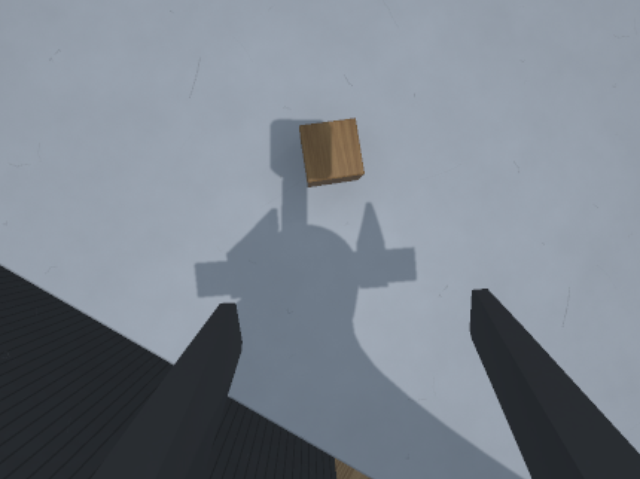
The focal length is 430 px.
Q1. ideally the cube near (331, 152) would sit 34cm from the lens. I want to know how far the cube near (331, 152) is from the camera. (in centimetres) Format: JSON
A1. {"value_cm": 29}

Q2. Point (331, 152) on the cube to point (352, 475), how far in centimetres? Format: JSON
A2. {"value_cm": 116.4}

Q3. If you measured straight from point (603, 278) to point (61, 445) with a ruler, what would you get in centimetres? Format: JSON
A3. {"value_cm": 74.2}

